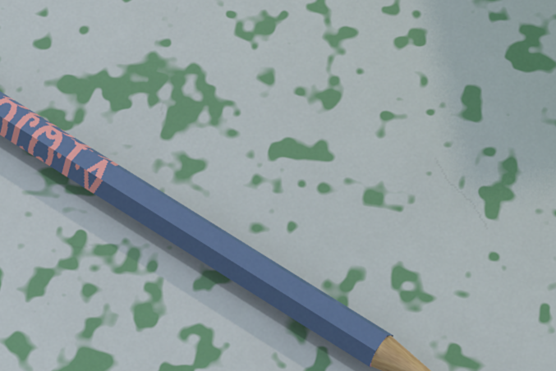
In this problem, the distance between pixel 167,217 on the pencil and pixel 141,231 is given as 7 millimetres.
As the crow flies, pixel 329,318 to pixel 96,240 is 38 millimetres.
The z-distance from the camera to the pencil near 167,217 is 323 millimetres.
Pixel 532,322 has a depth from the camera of 319 millimetres.
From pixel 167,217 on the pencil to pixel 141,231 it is 7 millimetres.
